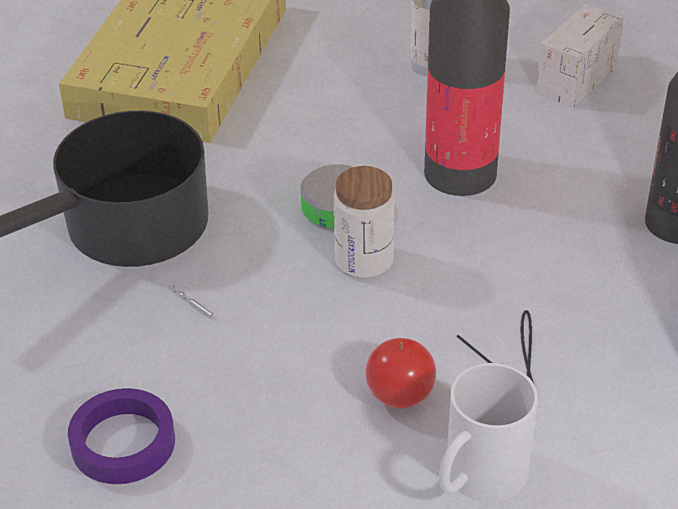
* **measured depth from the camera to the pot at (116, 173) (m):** 1.68
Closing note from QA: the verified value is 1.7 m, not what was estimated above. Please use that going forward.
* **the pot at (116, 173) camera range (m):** 1.7
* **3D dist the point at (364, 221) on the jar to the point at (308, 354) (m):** 0.16
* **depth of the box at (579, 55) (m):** 1.75
